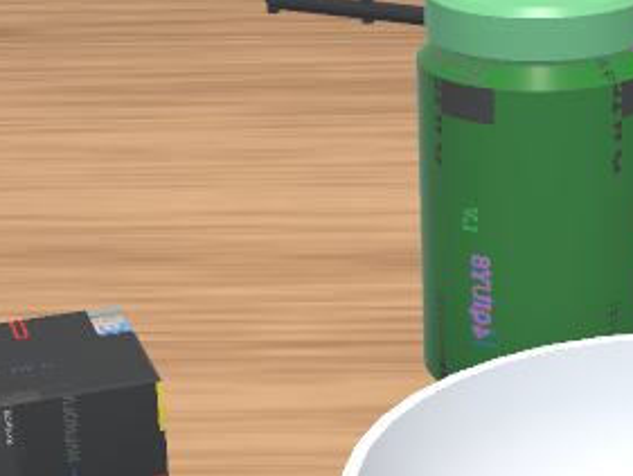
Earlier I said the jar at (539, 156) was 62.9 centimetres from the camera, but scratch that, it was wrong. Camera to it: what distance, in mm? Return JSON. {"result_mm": 579}
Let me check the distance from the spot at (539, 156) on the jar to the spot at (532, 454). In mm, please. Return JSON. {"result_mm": 93}
